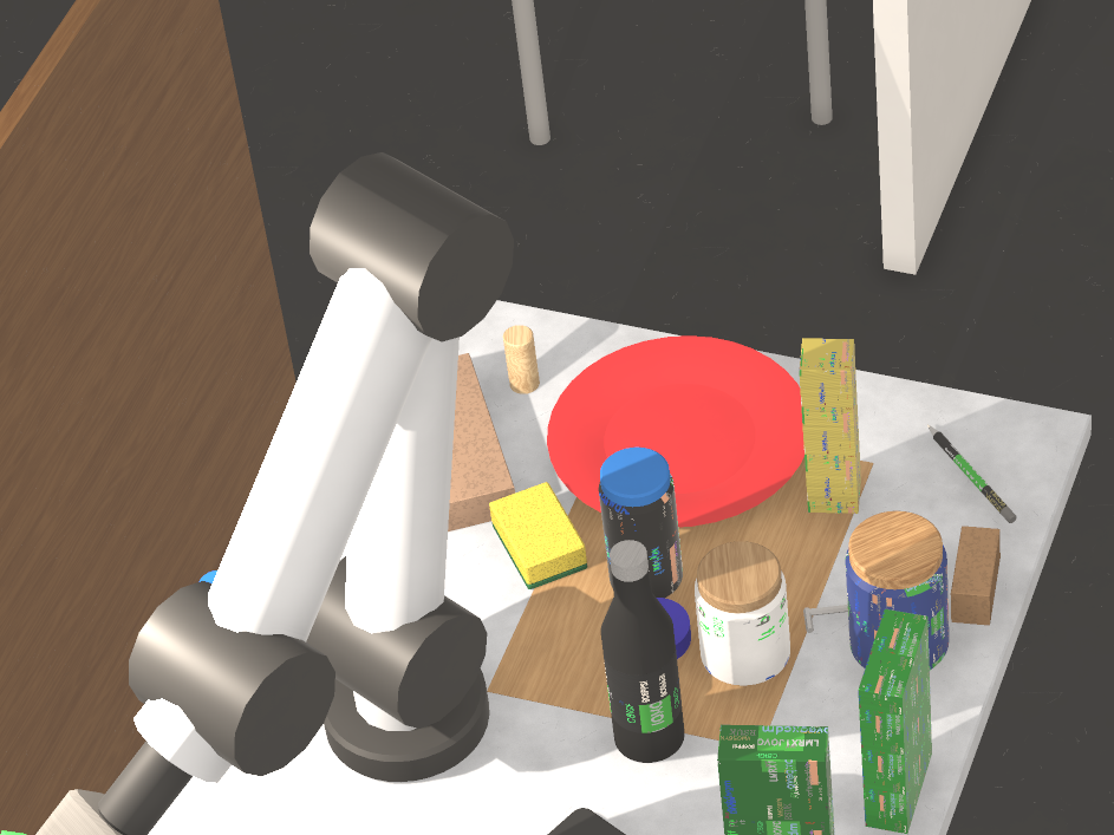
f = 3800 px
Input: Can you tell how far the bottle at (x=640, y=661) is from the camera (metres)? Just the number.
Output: 3.11
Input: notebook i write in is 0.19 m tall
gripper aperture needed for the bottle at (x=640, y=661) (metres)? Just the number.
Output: 0.06
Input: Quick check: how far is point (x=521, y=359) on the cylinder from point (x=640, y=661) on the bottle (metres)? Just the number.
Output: 0.47
